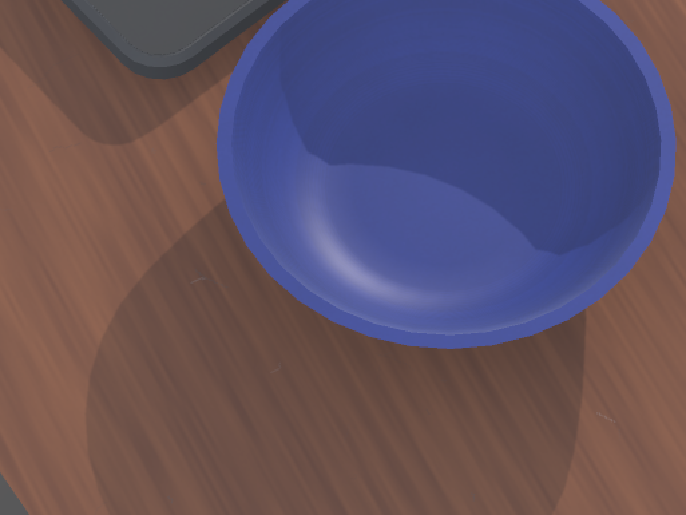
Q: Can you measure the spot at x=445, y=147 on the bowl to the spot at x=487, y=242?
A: 23 millimeters
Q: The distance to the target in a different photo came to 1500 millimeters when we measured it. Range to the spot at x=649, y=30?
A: 761 millimeters
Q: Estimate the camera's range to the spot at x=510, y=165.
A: 741 millimeters
